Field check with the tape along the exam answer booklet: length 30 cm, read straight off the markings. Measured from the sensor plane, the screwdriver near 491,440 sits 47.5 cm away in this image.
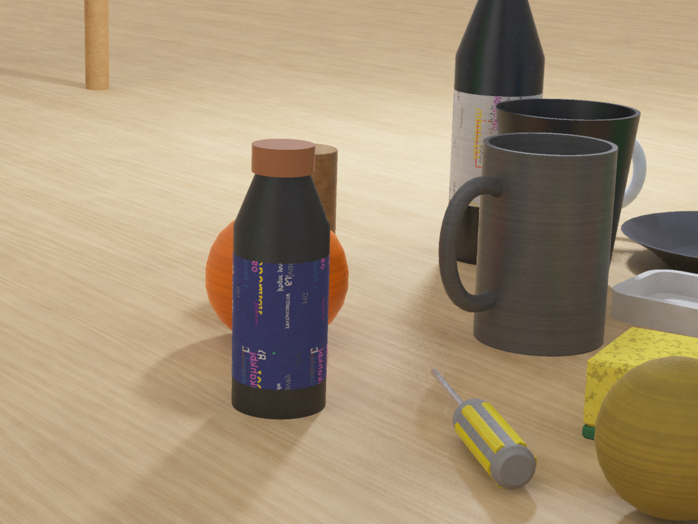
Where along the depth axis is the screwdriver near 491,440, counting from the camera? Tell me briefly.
47.5 cm from the camera.
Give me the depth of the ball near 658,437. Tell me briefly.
43 cm.
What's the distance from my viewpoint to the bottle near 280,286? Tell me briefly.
The camera is 51.5 cm from the bottle near 280,286.
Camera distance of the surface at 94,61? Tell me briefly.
128.7 cm.
